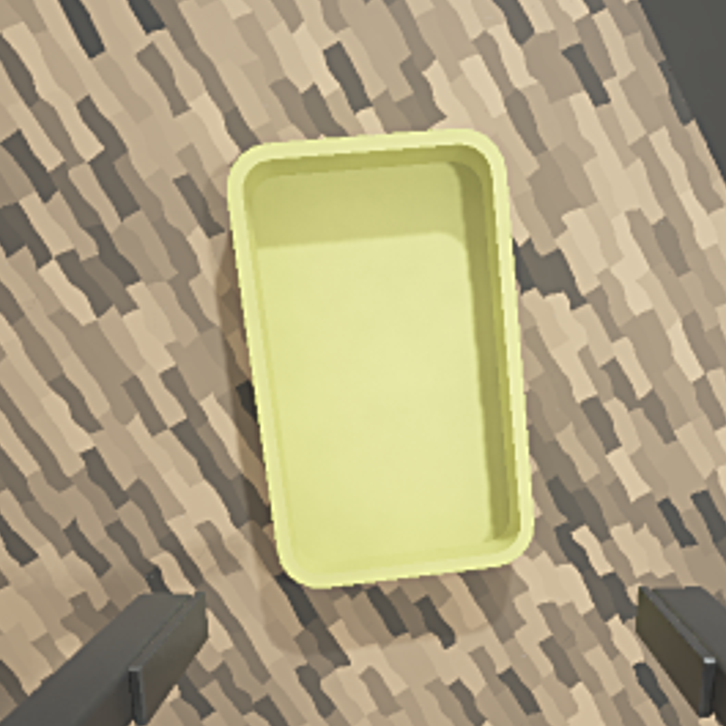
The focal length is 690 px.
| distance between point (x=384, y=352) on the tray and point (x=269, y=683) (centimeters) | 20.3 |
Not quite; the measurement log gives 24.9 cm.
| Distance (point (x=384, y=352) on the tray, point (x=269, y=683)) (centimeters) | 24.9 |
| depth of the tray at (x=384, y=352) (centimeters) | 47.6 |
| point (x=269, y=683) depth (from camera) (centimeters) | 47 |
